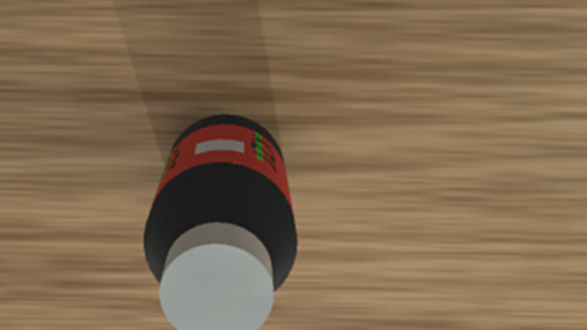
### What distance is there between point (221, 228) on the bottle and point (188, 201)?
~16 mm

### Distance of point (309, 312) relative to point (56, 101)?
~139 mm

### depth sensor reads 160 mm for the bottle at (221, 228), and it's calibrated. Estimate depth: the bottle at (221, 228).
160 mm

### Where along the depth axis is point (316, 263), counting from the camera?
~257 mm

